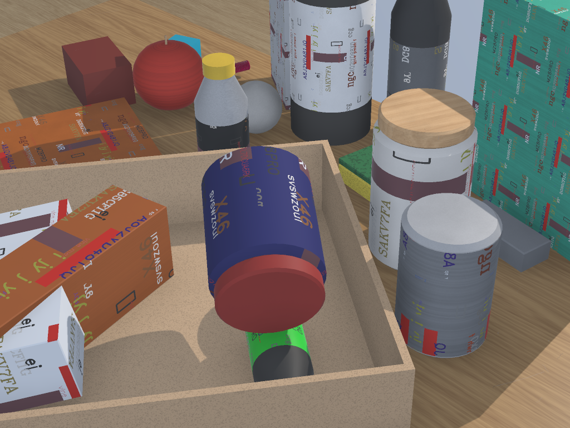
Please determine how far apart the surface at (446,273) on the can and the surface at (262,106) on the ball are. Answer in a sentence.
A straight line from the surface at (446,273) on the can to the surface at (262,106) on the ball would be 0.37 m long.
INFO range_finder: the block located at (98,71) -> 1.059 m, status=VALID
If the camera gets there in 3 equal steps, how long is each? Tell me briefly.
Going by the figure you gave, it's 0.353 m.
